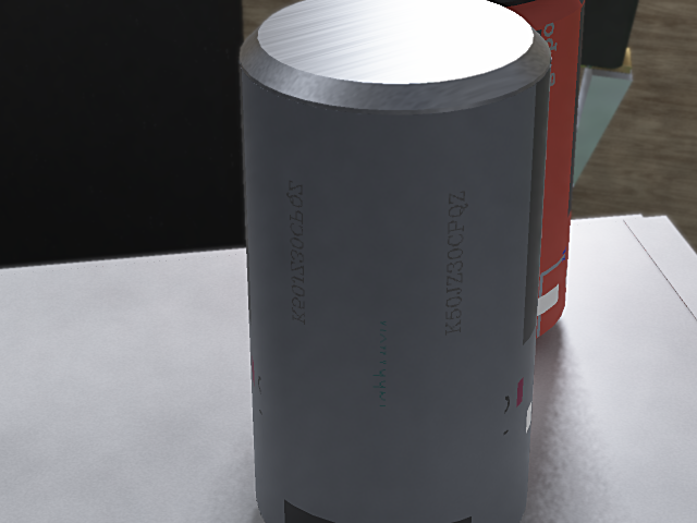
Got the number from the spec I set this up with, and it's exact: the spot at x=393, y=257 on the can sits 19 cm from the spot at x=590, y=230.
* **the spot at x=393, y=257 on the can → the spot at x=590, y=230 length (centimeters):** 19
